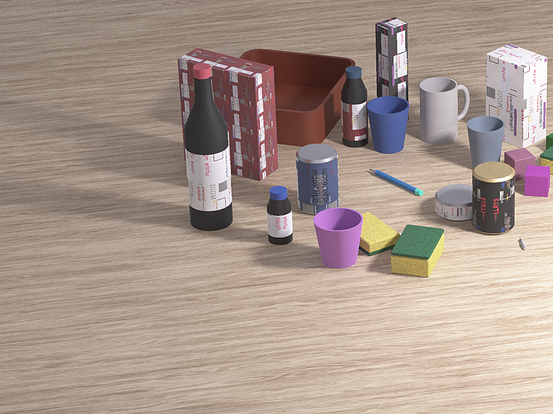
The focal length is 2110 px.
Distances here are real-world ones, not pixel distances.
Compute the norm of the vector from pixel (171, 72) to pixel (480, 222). 0.93 meters
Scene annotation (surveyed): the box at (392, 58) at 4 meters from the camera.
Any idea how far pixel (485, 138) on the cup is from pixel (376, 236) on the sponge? 0.34 meters
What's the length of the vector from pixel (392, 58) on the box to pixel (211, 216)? 0.53 meters
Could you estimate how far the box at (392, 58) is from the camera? 4 meters
